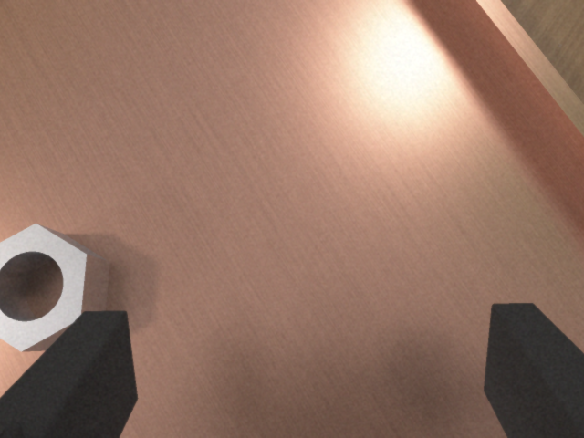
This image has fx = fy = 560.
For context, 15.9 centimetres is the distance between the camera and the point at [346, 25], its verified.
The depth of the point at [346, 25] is 15.9 centimetres.
